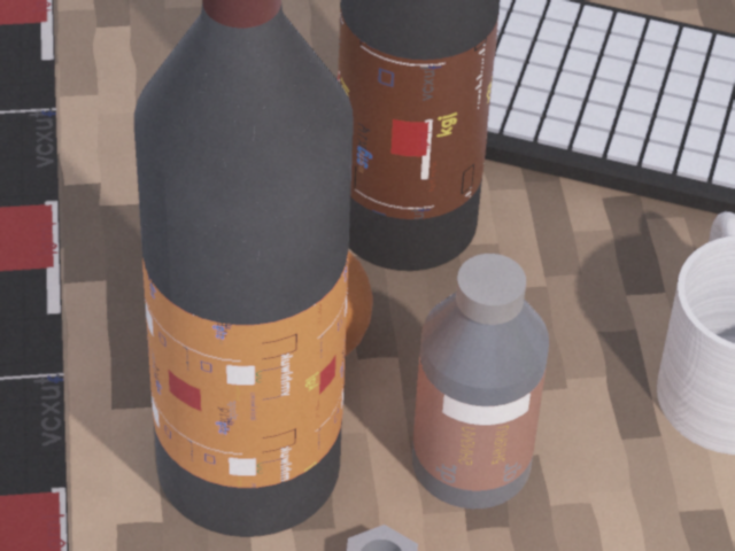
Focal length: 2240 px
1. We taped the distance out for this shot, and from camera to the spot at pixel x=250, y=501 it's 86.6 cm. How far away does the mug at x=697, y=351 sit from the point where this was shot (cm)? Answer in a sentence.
The scene depth at the mug at x=697, y=351 is 88.5 cm.
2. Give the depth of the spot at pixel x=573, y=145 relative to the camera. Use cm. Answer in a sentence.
The camera sees the spot at pixel x=573, y=145 at a depth of 101.2 cm.
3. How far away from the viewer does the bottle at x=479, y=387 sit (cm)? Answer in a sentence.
Measured from the camera, the bottle at x=479, y=387 is 83.8 cm away.
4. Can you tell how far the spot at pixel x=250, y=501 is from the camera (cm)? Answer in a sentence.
The spot at pixel x=250, y=501 has a depth from the camera of 86.6 cm.
